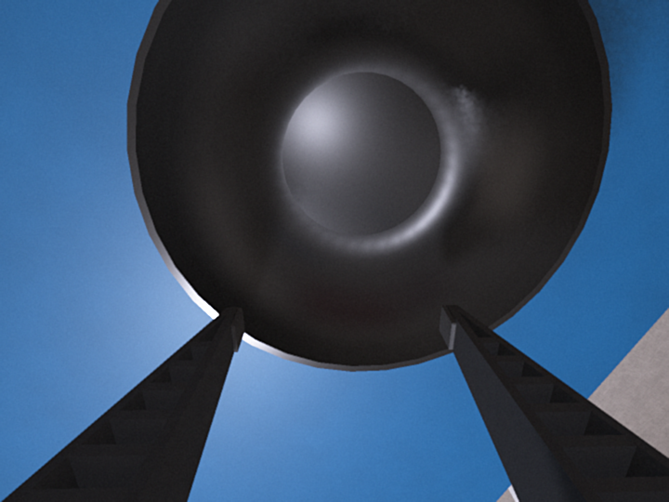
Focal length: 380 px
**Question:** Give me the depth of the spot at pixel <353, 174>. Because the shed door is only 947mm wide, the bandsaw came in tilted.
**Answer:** 186mm

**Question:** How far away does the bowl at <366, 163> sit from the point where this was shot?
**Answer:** 184mm

